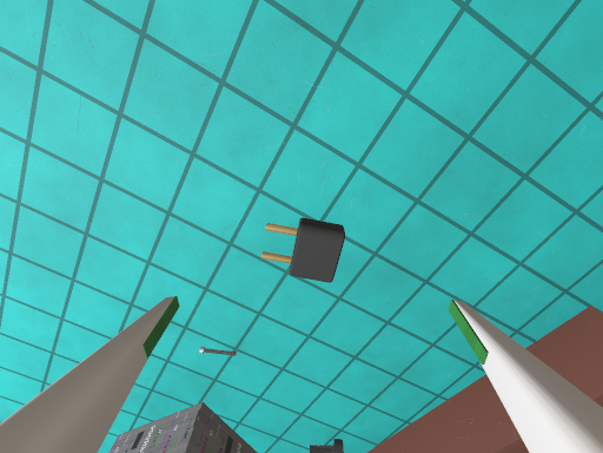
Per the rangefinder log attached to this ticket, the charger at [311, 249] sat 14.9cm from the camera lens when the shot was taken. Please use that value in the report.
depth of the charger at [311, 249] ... 14.9cm
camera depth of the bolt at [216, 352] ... 20.1cm
